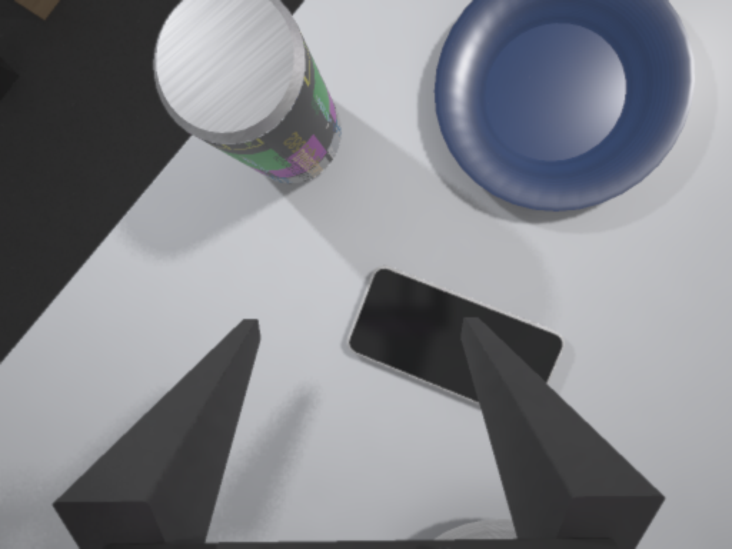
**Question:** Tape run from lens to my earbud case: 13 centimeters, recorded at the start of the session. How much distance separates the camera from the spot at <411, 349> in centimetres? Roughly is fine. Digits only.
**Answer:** 28

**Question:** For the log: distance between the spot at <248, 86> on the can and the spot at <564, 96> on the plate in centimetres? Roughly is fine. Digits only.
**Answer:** 21

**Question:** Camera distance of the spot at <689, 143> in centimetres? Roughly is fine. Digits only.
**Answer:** 26

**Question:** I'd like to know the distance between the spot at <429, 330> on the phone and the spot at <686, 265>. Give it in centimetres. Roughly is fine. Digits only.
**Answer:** 18

